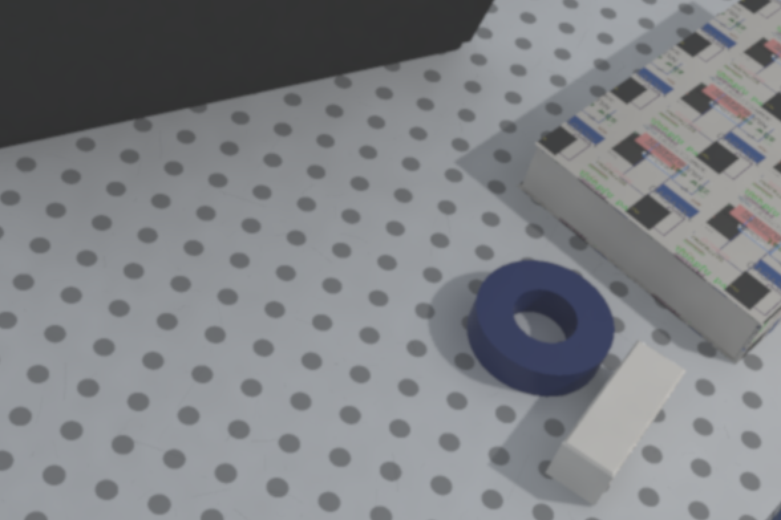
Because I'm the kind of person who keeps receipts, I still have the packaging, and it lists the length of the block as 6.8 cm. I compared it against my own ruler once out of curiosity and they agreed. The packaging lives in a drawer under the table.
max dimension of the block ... 6.8 cm.
